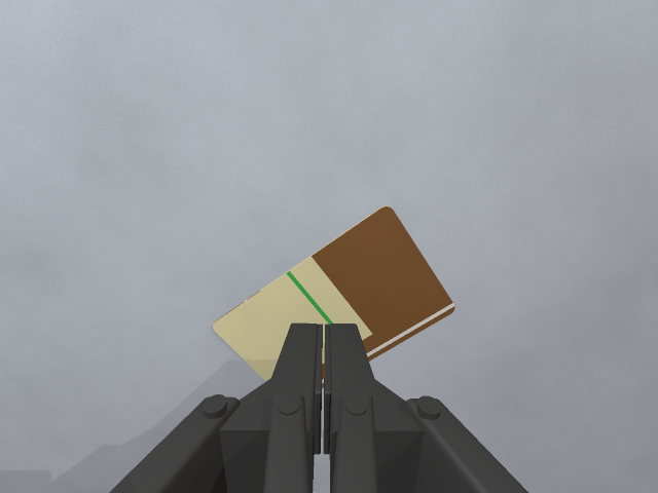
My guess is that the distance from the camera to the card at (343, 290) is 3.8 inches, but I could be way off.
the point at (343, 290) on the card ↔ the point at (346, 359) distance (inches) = 1.5
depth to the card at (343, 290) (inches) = 4.3
